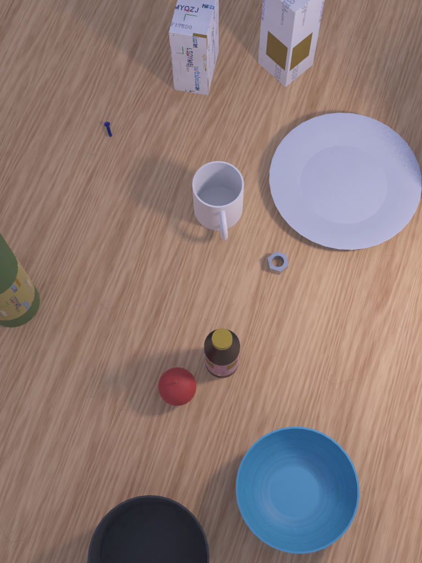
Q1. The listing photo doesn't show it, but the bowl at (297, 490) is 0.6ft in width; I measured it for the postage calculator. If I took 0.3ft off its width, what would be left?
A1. Going by the figure you gave, it's 0.3ft.

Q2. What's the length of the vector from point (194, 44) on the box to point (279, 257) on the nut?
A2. Straight line: 1.3ft.

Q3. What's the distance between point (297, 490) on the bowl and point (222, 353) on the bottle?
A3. It comes to 0.8ft.

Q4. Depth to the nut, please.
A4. The depth is 4.5ft.

